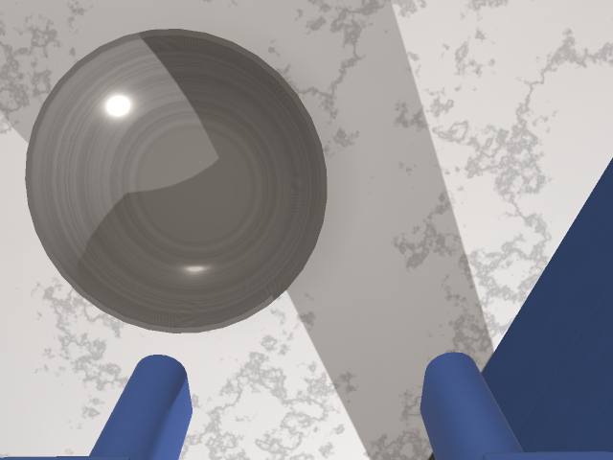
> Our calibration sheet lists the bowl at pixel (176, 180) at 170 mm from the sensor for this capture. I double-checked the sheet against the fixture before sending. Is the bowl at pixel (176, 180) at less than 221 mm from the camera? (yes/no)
yes
